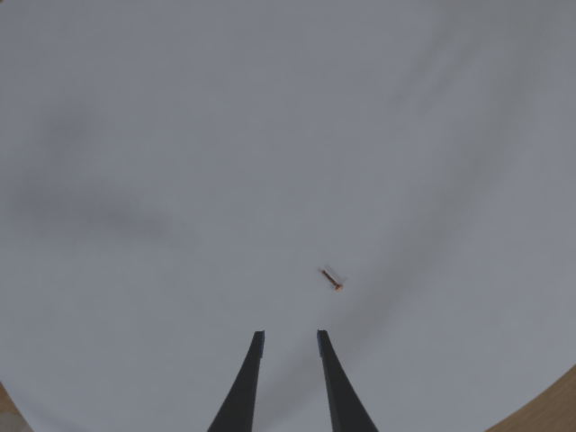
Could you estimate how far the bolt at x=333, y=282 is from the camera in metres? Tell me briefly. That's 0.227 metres.
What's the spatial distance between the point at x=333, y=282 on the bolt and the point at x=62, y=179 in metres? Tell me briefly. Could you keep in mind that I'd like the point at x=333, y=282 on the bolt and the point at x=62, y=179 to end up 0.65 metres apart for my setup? About 0.302 metres apart.
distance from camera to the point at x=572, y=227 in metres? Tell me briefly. Approximately 0.219 metres.
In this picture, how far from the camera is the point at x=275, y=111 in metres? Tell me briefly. That's 0.22 metres.
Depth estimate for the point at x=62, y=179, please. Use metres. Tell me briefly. 0.231 metres.
